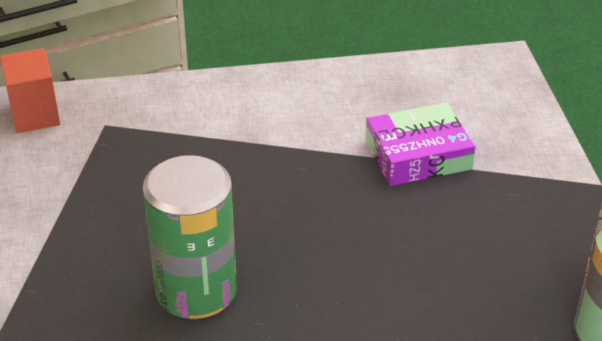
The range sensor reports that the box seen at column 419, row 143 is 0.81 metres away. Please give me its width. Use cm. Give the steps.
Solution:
Distance = 81.0 cm (given)
Opposite edges: (372, 153), (466, 134)
Apparent span = √((466 - 372)² + (153 - 134)²) = 96 px
Focal length ≈ 1120 px
True span = distance × apparent span / focal length = 81.0 × 96 / 1120 = 6.9 cm
